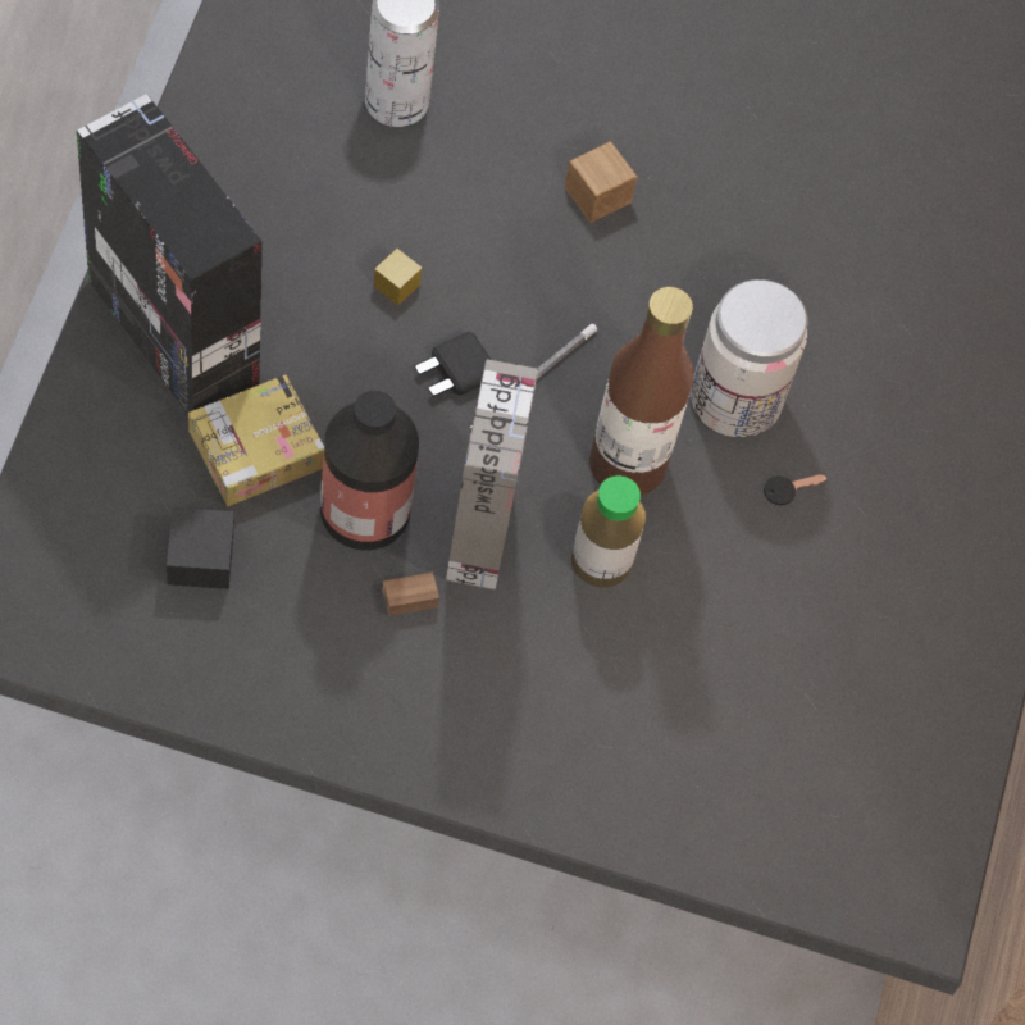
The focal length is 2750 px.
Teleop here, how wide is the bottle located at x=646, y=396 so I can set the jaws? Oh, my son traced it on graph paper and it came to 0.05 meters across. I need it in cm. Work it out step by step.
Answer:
Real size = 5.0 cm (your figure)
No estimate is needed, so the answer is 5.0 cm.
